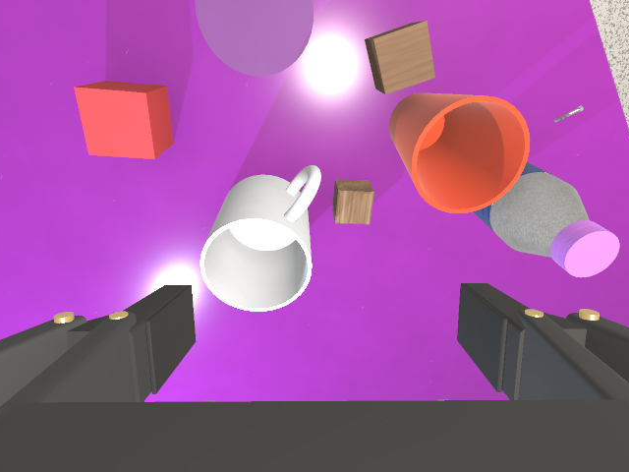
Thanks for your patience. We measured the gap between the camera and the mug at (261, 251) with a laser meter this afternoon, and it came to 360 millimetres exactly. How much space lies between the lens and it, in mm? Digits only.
360

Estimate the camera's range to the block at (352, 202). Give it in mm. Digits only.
311

